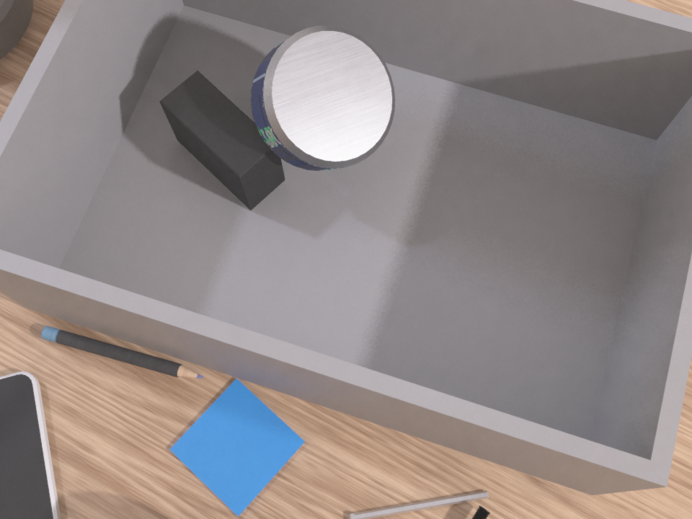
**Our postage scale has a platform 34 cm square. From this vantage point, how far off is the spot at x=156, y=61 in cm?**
56.8 cm

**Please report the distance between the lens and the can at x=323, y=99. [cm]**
45.9 cm

